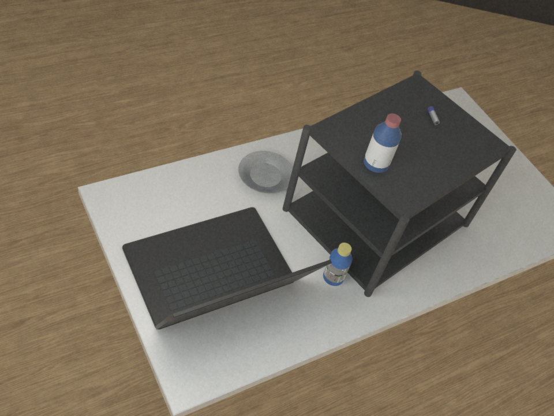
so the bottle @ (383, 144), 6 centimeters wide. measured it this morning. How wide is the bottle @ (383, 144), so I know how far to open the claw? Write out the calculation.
Physical size ≈ 6.0 cm, as given
So the width is 6.0 cm.
